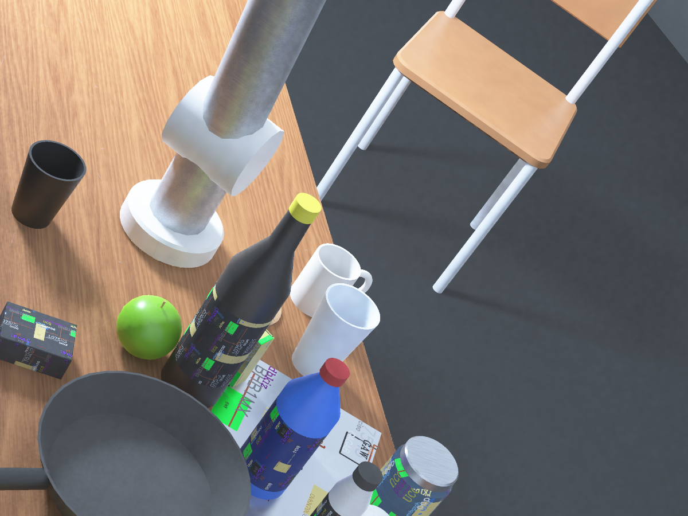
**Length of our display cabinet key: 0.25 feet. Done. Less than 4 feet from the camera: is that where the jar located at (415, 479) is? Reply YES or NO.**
NO

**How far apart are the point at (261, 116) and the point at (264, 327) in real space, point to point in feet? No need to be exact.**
Measured in 3D, the distance from the point at (261, 116) to the point at (264, 327) is 1 foot.

